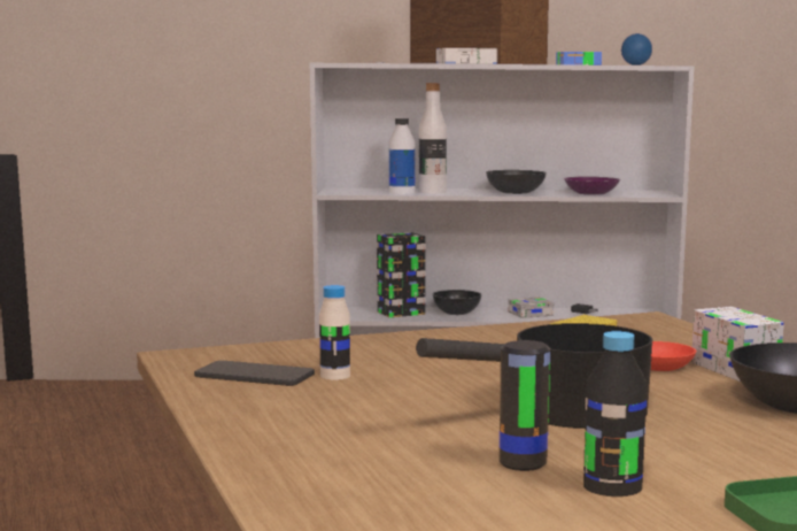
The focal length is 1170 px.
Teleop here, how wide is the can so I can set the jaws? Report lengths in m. 0.05 m
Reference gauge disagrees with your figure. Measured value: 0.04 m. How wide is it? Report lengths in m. 0.04 m
